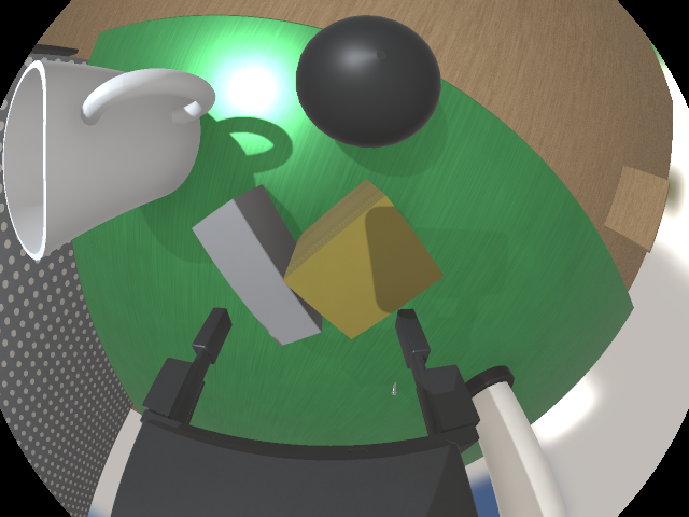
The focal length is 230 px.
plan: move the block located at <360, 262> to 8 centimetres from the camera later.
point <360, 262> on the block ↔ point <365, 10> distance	125.2 centimetres
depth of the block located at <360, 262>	9.8 centimetres
